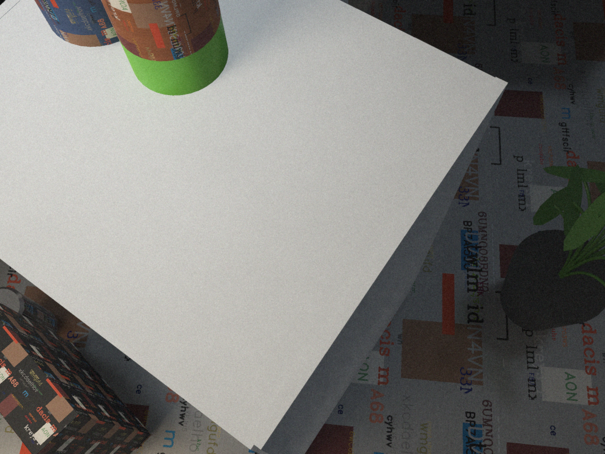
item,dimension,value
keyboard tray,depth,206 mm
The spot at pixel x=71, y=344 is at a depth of 899 mm.
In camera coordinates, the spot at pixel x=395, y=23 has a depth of 1141 mm.
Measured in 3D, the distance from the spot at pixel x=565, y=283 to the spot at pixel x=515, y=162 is 280 mm.
